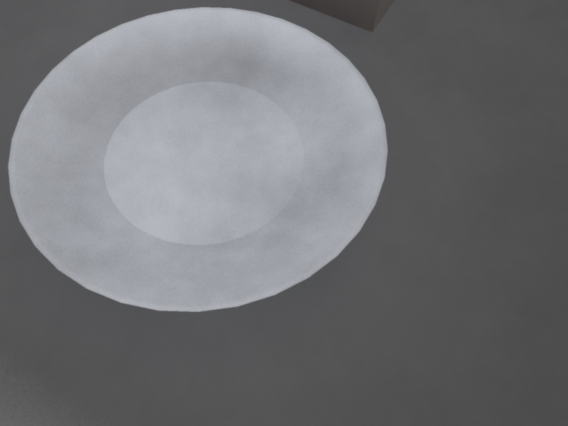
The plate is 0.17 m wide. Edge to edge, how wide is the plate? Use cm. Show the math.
Physical span ≈ 17.0 cm (given)
Answer: 17.0 cm
